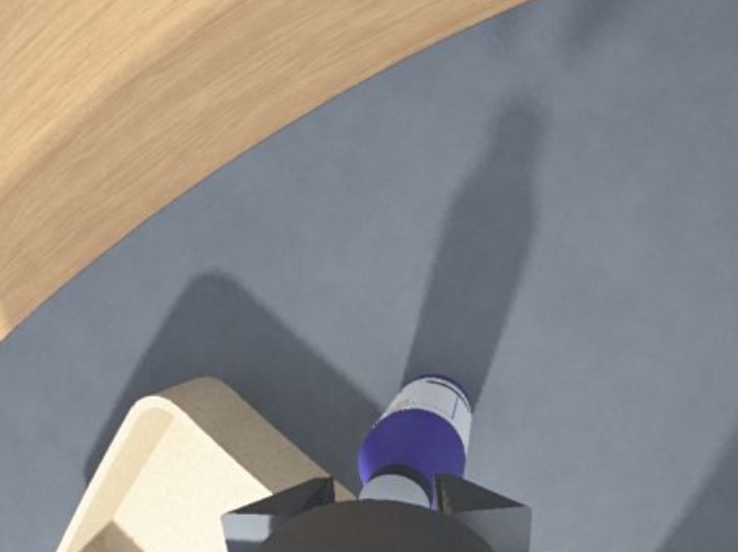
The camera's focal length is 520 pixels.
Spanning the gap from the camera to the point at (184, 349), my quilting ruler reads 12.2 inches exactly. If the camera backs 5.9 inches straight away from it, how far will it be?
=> 18.1 inches.
